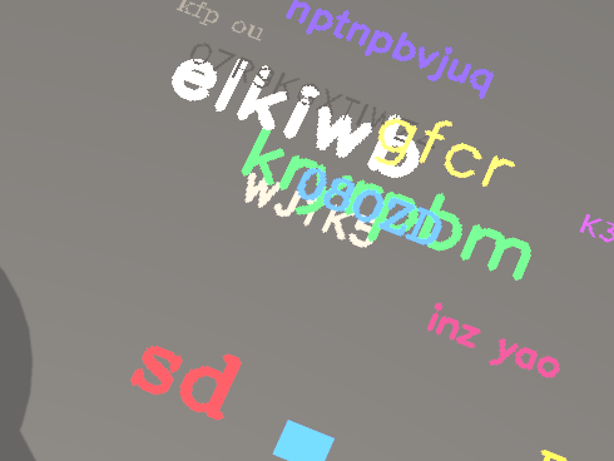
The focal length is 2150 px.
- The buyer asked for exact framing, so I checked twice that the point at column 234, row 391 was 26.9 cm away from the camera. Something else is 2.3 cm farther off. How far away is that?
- 29.2 cm
